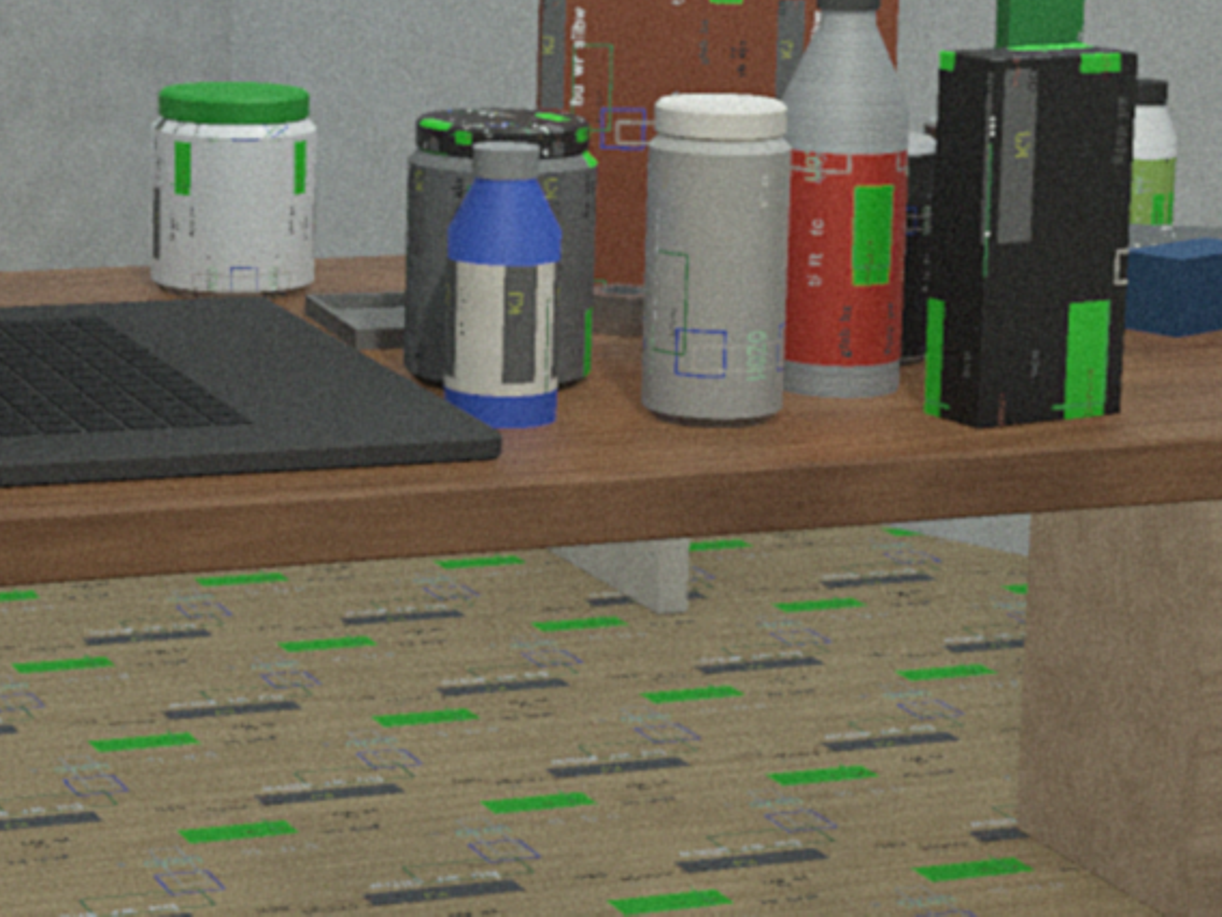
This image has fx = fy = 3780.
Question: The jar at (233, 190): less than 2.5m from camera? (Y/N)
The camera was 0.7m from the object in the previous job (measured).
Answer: Y.

